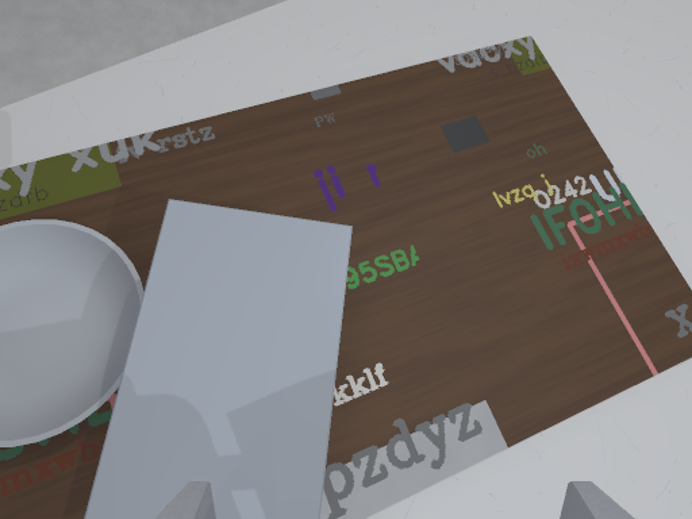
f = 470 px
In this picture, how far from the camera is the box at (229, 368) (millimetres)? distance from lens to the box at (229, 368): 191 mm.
191 mm

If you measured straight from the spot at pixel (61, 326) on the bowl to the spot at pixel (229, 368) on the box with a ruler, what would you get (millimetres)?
136 mm

